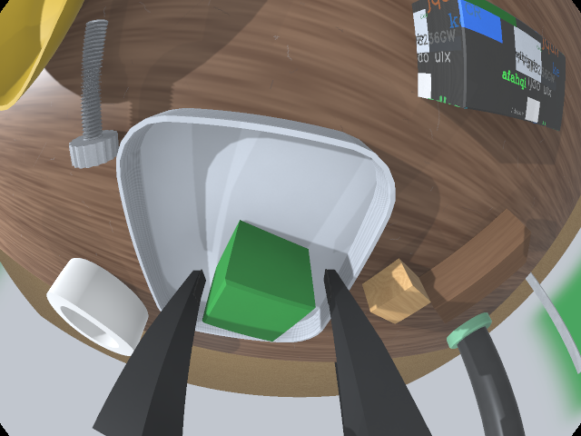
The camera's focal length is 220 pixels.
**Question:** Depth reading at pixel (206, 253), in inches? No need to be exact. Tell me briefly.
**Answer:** I'd estimate 5 inches.

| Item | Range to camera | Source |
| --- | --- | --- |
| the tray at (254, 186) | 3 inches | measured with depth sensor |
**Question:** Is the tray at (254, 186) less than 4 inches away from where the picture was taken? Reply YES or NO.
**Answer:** YES.

